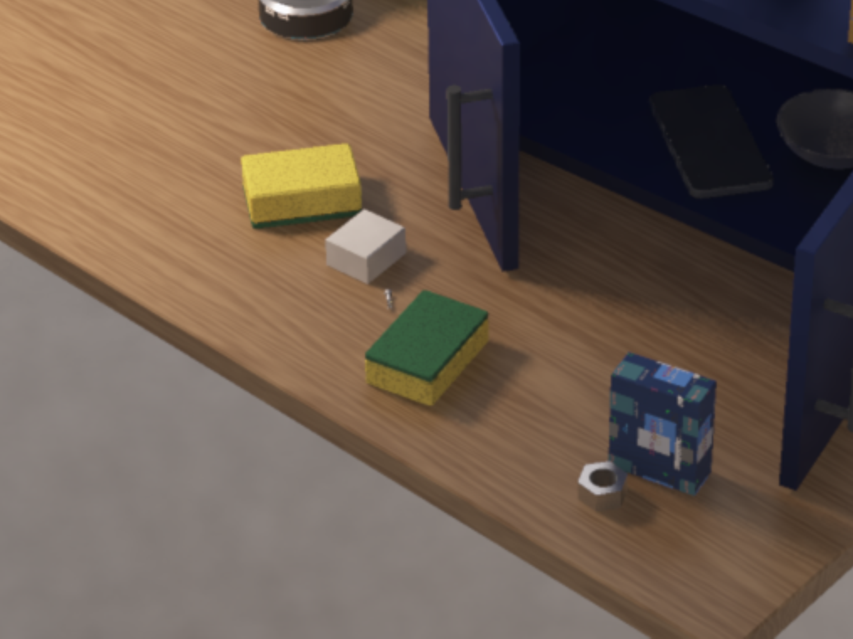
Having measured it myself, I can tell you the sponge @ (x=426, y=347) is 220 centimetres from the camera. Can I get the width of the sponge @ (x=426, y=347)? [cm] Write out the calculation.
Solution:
Depth ≈ 220.0 cm (given)
Opposite edges: (395, 320), (458, 373)
Size in the image = sqrt((458 - 395)^2 + (373 - 320)^2) = 82 px
Focal length ≈ 2870 px
Actual size = depth * size in the image / focal length = 220.0 * 82 / 2870 = 6.3 cm
